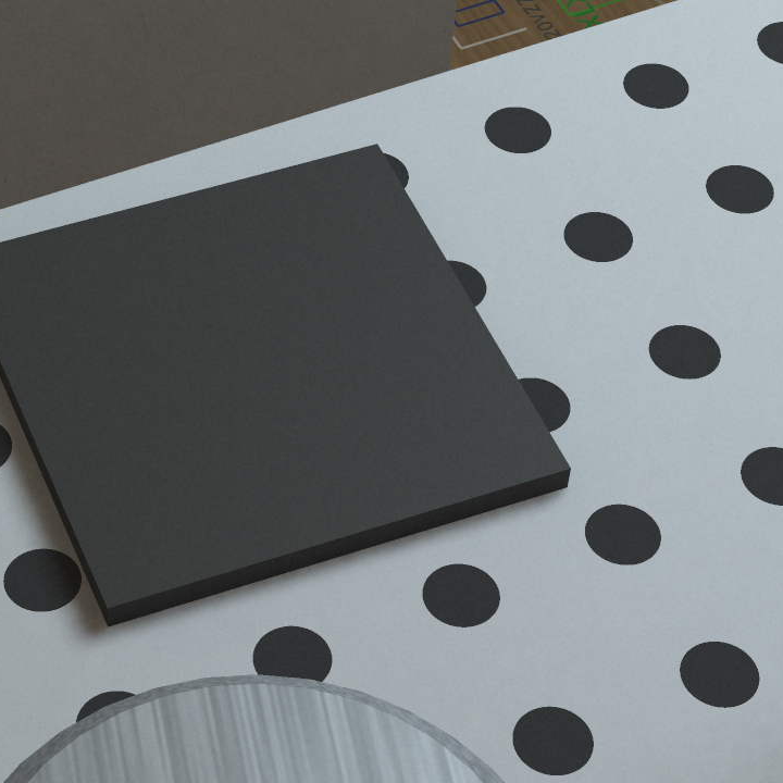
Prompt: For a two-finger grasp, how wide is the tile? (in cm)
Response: 9 cm.

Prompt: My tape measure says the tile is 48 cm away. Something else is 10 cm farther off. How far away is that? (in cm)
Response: 58 cm.

